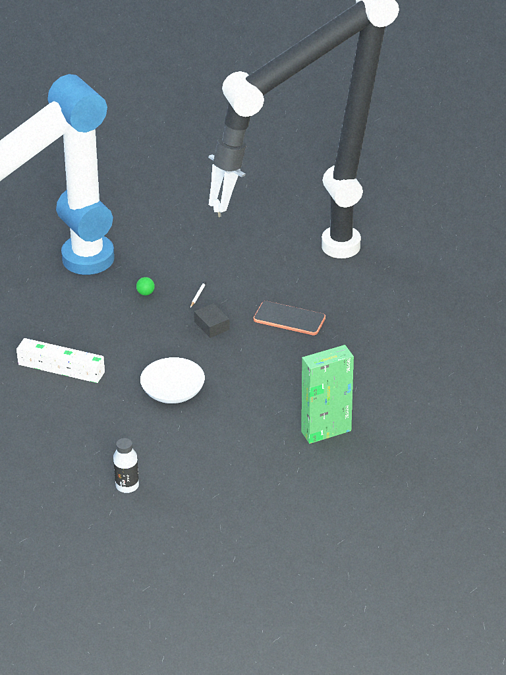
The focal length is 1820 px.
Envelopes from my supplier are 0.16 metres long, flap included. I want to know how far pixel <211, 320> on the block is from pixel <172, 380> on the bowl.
0.18 metres

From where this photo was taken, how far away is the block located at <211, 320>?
3.85 metres

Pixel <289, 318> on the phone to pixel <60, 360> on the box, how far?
0.5 metres

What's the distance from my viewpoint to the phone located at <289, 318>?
3.89 metres

